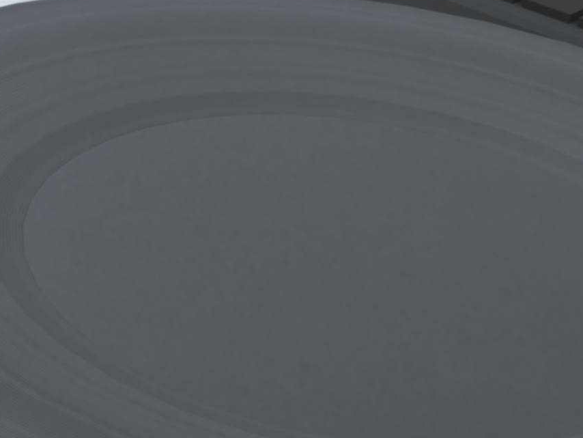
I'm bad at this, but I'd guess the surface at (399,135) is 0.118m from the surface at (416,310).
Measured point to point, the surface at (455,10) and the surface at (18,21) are 0.14m apart.
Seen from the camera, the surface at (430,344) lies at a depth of 0.414m.
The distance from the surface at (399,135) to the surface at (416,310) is 0.093m.
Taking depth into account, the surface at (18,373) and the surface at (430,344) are 0.093m apart.
